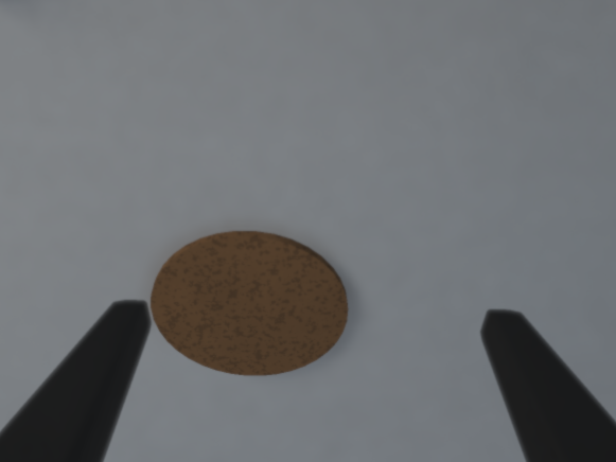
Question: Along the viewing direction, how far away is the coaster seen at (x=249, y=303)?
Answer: Roughly 21.9 cm.

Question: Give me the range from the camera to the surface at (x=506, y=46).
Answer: Roughly 15.7 cm.

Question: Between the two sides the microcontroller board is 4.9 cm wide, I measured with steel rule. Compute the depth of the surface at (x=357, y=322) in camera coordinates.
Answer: Roughly 23.3 cm.

